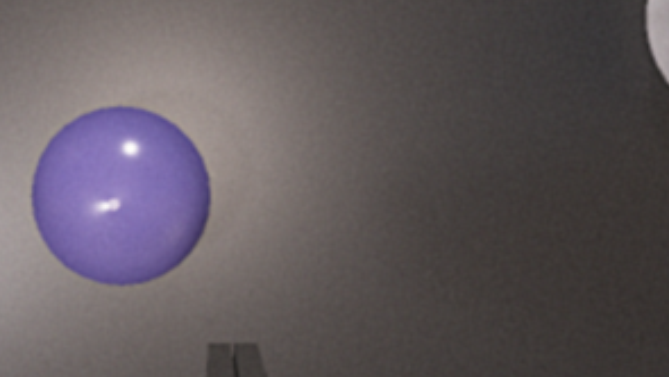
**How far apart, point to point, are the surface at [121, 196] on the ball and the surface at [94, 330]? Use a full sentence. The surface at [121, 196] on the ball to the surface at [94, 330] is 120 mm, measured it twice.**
Measured in 3D, the distance from the surface at [121, 196] on the ball to the surface at [94, 330] is 120 mm.

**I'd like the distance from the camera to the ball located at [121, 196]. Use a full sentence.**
The depth of the ball located at [121, 196] is 286 mm.

